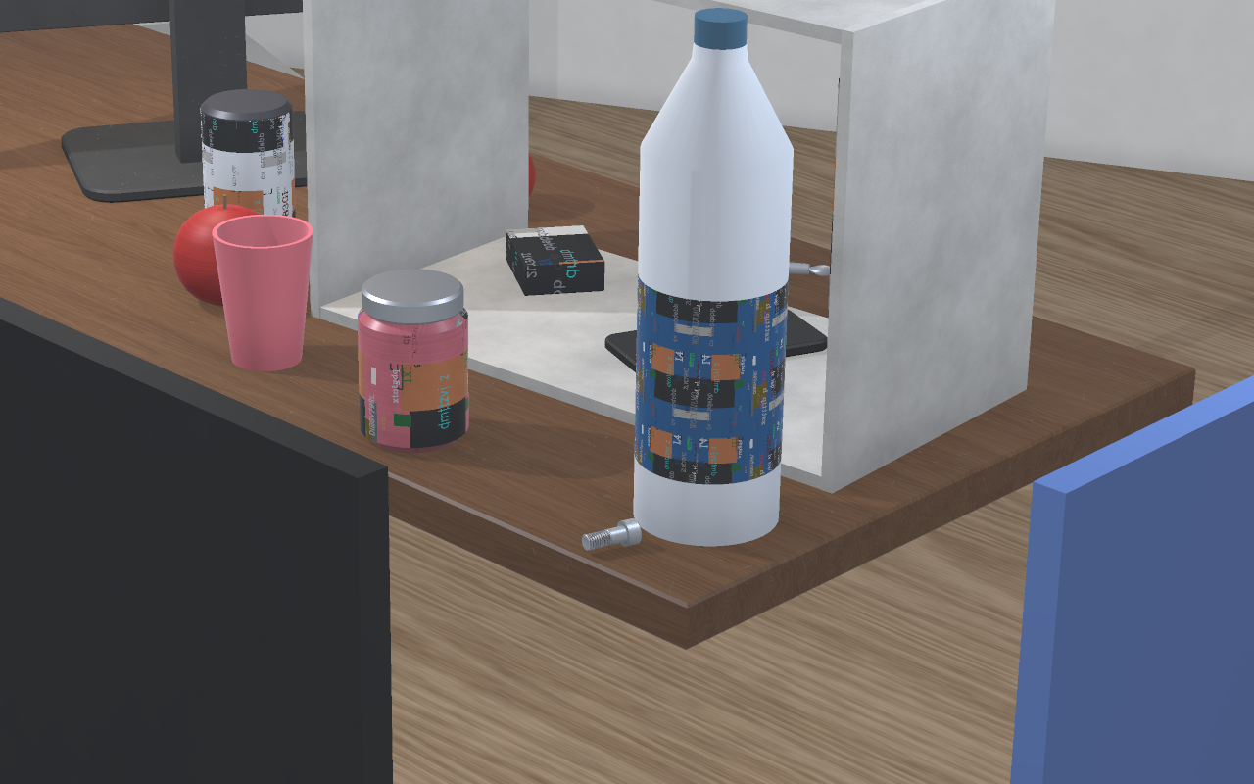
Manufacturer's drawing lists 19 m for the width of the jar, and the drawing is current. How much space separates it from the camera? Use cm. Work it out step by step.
19 m can't be right, so I'll go by the picture.
Actual size: about 6.8 cm
Edges: (359, 360), (467, 360)
Size in the image = 467 - 359 = 108 px
Focal length: about 2990 px
Depth = focal length * actual size / size in the image = 2990 * 6.8 / 108 = 188.3 cm
